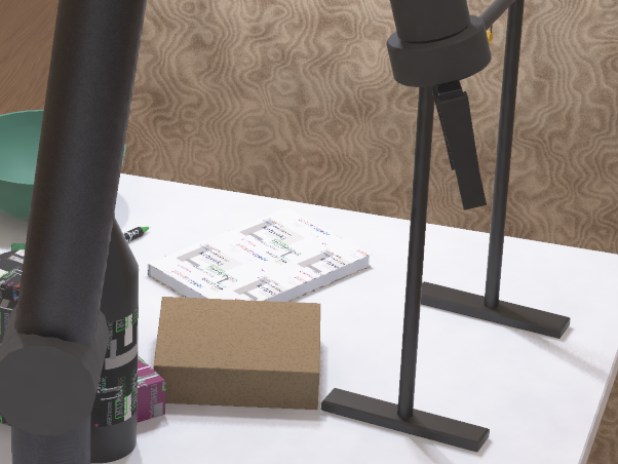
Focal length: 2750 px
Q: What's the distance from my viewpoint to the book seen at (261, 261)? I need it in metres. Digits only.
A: 2.85
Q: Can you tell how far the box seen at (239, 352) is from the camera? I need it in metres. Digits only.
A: 2.64
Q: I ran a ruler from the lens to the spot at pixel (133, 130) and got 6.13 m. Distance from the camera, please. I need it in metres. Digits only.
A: 6.13
